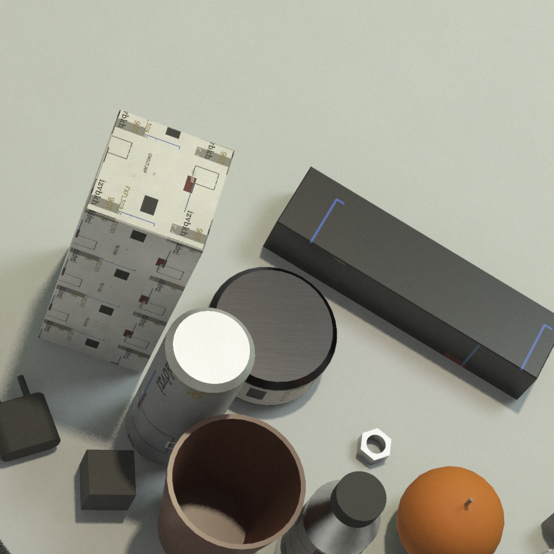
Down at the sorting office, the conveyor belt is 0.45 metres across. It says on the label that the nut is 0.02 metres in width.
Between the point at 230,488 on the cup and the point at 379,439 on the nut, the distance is 0.1 metres.
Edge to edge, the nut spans 0.02 metres.
